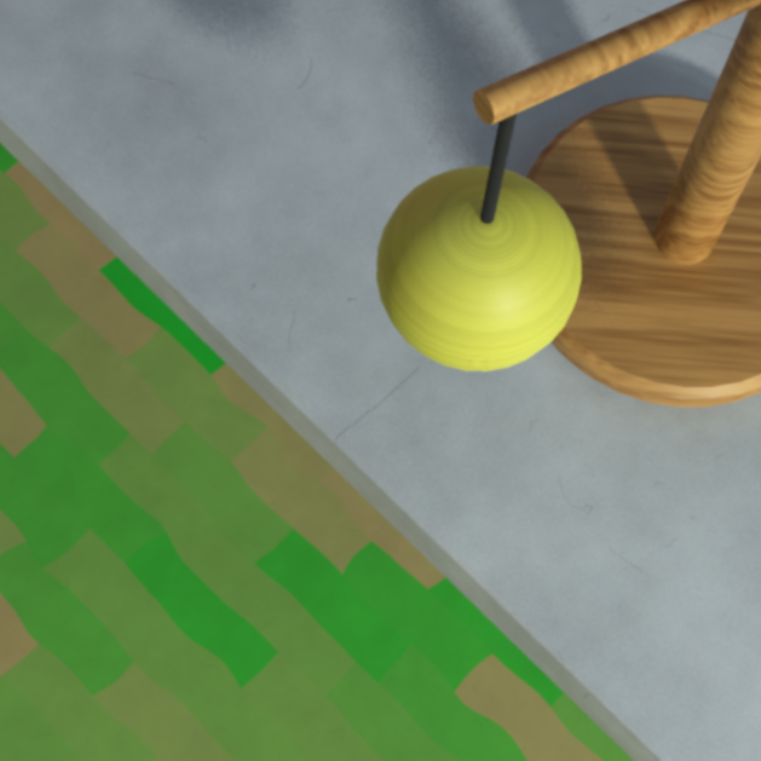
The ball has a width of 6 centimeters.
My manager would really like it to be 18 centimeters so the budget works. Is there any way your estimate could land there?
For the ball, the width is 6 centimeters.
